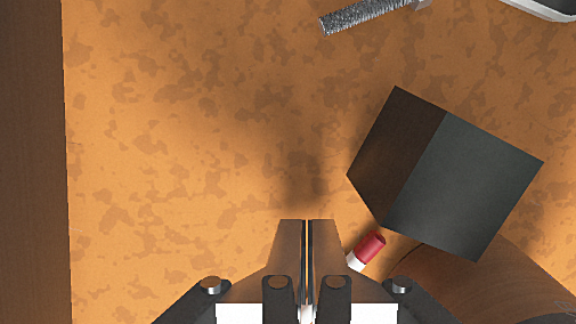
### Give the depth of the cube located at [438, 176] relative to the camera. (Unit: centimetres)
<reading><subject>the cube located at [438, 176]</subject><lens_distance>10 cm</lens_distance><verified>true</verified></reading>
10 cm

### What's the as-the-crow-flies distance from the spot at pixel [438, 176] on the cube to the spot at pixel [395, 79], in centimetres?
3.9 cm

